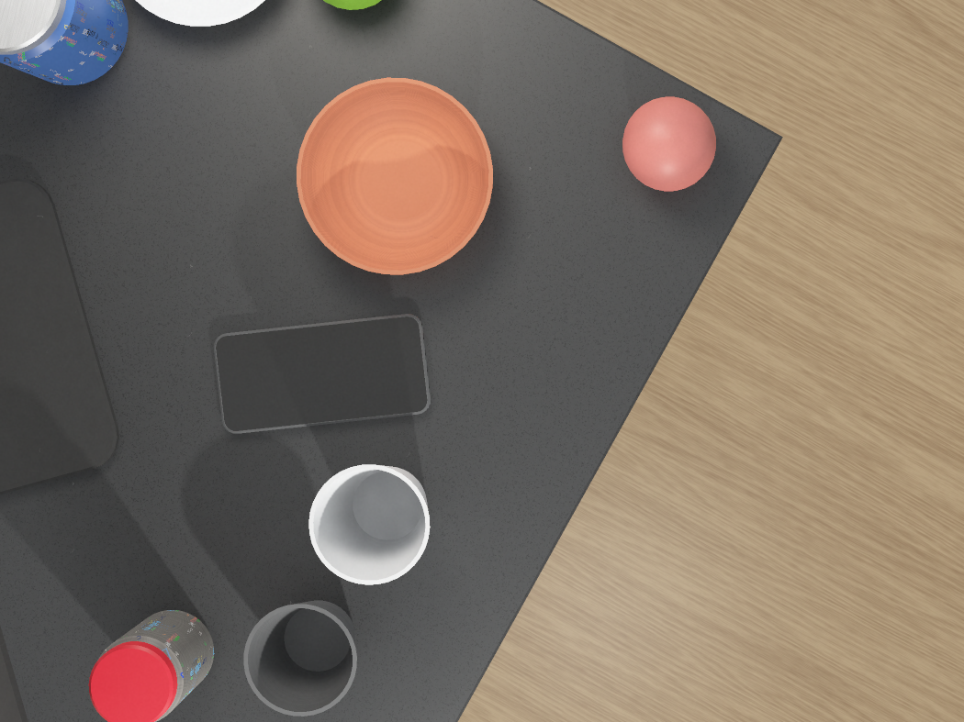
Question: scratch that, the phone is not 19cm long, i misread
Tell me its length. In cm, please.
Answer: Roughly 15.4cm

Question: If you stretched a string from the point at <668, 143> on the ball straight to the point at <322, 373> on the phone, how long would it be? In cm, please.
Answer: Roughly 30.4cm

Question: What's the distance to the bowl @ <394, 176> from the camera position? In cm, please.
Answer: Roughly 118.3cm

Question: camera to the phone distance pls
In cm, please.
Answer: Roughly 118.5cm

